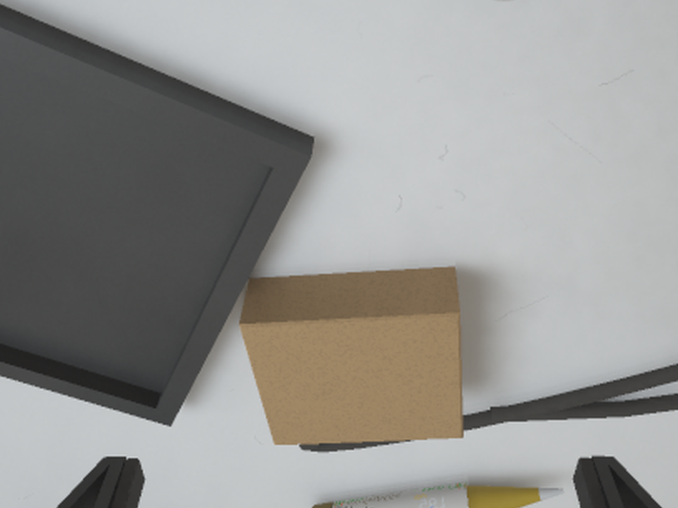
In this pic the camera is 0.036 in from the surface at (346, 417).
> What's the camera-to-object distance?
It looks closer to 9.8 in, so I'd double-check that 0.036 in.
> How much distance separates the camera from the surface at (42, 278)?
Roughly 9.5 in from the viewpoint.
